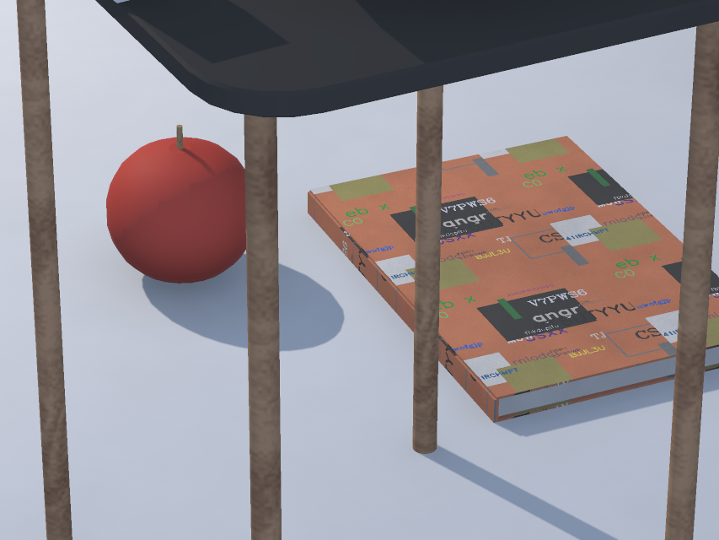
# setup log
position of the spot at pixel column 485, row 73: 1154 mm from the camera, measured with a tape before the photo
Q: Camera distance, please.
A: 1154 mm.
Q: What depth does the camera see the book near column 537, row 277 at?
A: 1684 mm.
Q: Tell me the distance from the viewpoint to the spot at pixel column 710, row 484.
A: 1540 mm.
